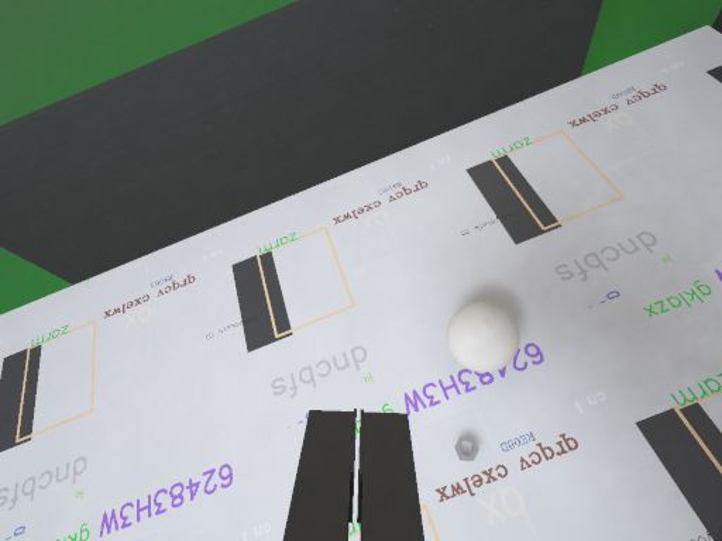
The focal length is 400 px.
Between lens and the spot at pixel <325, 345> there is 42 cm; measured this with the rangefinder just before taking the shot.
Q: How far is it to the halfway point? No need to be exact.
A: 21 cm
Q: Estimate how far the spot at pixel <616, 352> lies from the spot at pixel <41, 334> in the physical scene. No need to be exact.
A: 66 cm
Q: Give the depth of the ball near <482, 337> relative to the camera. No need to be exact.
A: 33 cm
